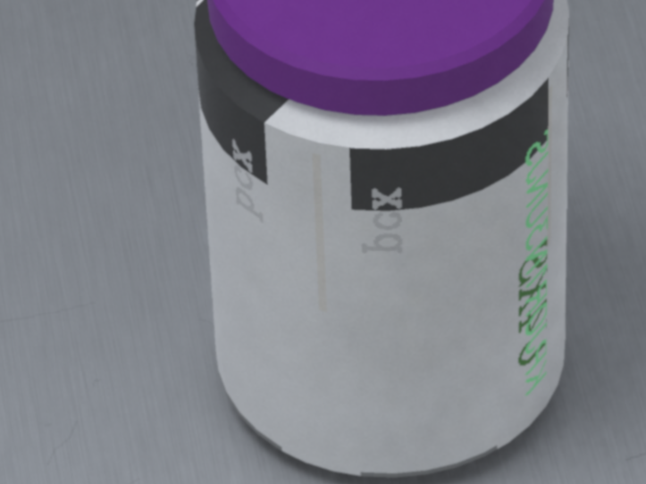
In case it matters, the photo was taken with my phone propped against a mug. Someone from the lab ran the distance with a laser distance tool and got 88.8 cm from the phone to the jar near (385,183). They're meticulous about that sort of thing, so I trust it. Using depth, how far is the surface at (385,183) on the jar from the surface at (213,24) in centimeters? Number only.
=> 4.7
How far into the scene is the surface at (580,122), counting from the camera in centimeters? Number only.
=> 103
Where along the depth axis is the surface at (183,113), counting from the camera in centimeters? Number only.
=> 103.6
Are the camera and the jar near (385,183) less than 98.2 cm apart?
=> yes
